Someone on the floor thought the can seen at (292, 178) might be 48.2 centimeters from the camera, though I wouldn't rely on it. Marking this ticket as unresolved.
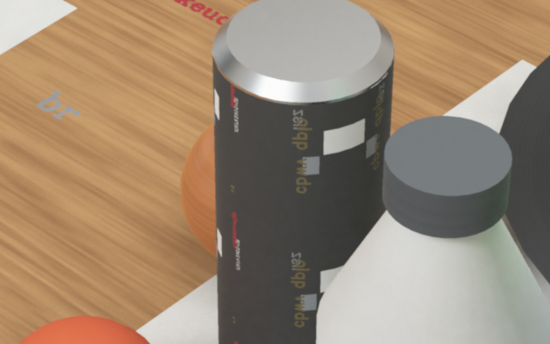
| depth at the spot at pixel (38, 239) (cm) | 73.4 |
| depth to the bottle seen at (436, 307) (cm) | 48.9 |
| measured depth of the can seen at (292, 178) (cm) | 59.7 |
